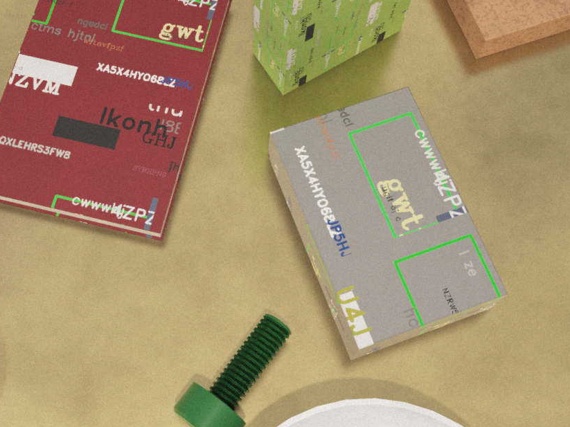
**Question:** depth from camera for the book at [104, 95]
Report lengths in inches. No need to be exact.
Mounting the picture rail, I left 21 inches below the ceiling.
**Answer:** 21

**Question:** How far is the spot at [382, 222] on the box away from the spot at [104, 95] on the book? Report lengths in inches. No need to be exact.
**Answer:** 8

